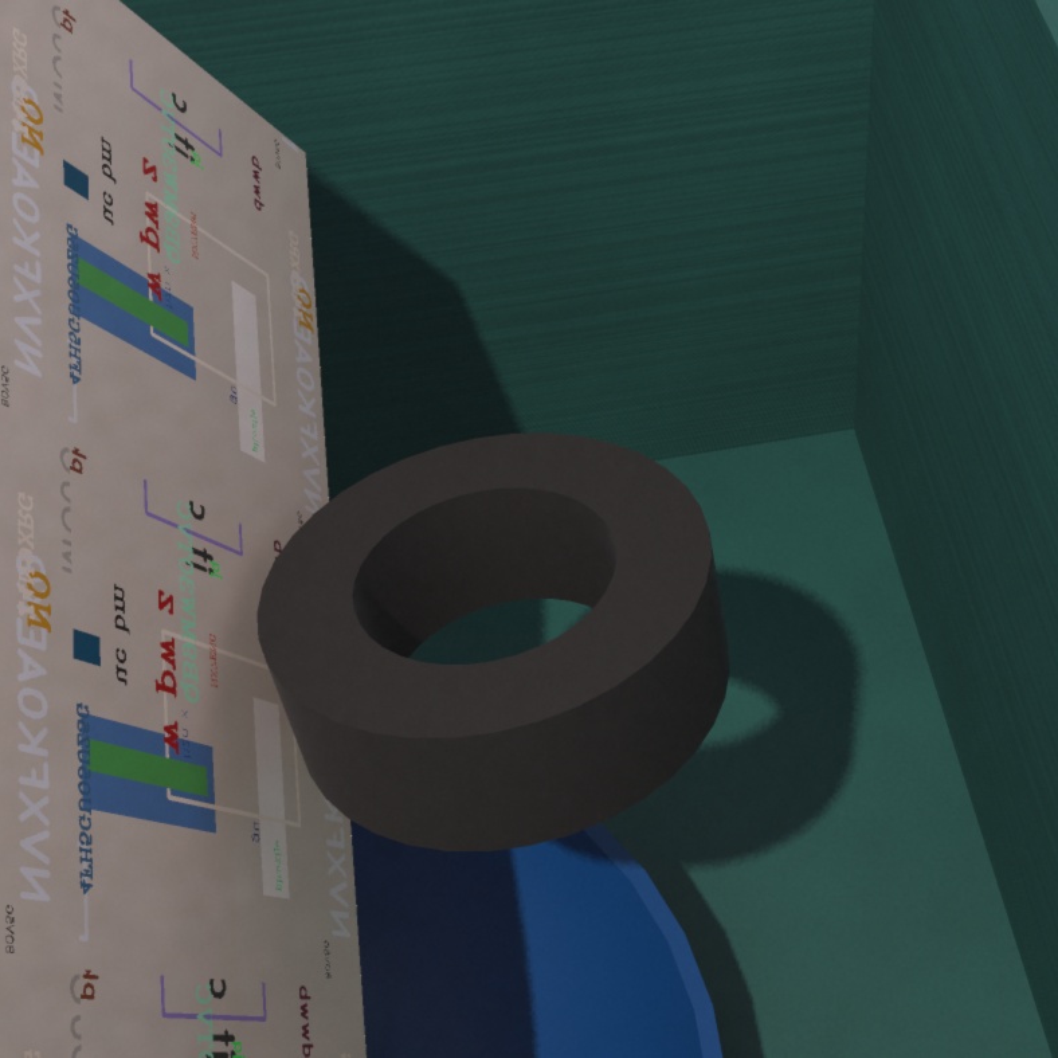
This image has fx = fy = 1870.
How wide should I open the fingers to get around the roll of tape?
5.2 cm
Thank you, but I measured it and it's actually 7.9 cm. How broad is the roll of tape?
7.9 cm
